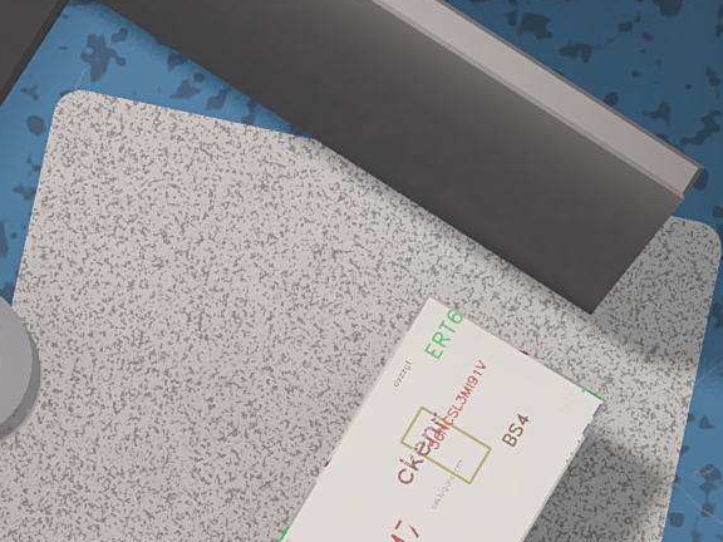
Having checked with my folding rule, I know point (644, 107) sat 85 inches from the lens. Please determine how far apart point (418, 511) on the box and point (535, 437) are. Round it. 2 inches.
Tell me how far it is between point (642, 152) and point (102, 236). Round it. 26 inches.
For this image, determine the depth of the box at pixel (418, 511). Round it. 76 inches.
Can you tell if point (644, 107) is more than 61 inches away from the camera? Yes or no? Yes.
